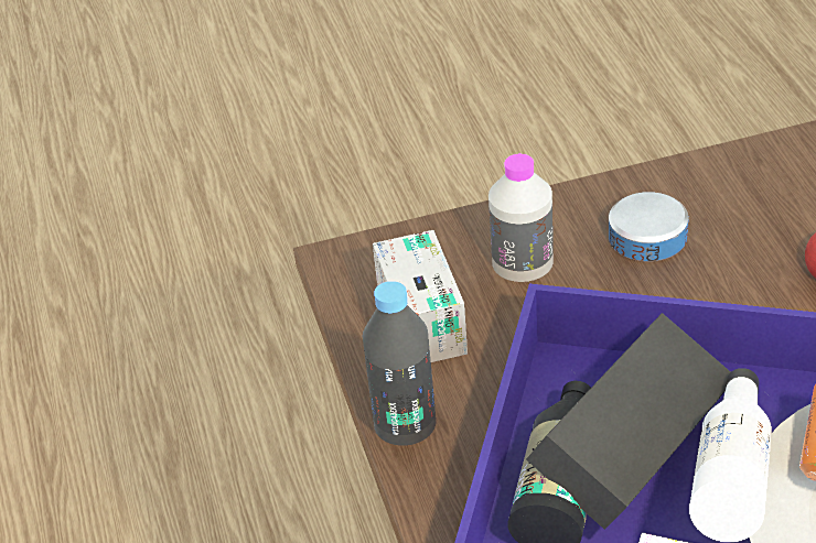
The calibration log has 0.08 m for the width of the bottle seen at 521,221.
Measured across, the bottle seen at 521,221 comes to 0.08 m.
